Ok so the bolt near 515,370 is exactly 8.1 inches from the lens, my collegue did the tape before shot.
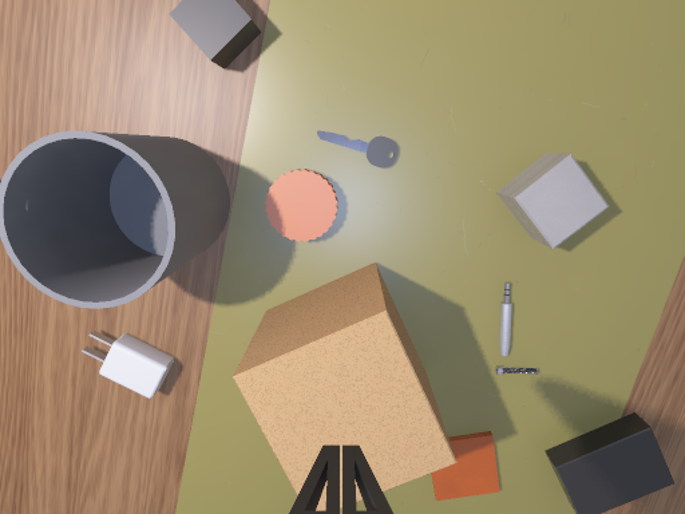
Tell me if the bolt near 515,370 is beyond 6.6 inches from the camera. Yes.
